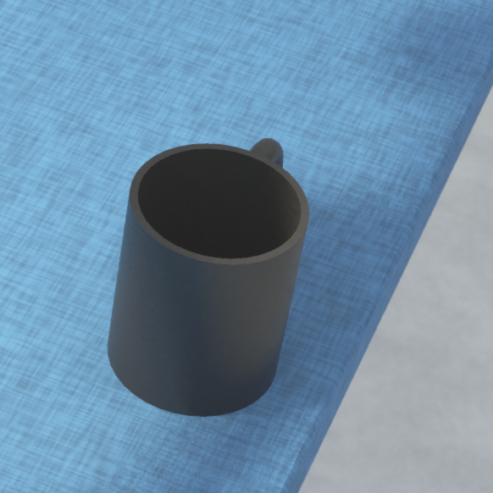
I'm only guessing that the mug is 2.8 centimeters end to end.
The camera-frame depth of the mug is 85.4 centimeters.
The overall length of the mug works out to 10.1 centimeters.
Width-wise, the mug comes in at 6.4 centimeters.
